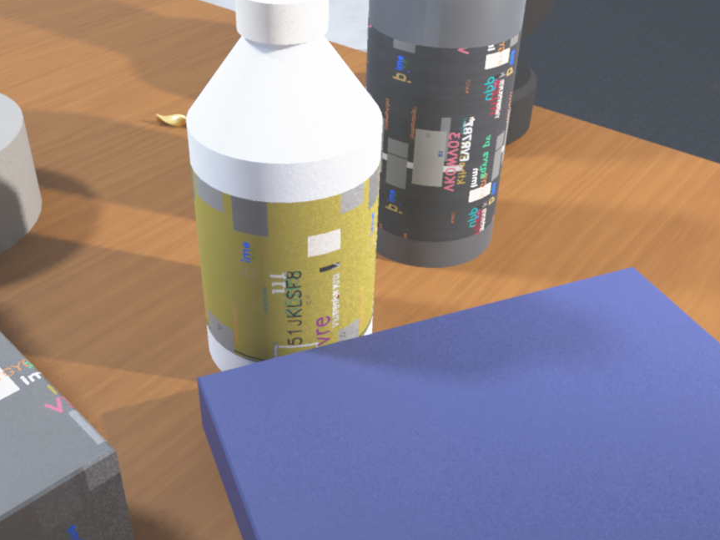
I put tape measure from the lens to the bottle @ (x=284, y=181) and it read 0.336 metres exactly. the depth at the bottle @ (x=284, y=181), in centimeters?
33.6
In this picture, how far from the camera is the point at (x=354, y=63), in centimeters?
73.6
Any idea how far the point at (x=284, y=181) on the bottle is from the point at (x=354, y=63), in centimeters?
42.6
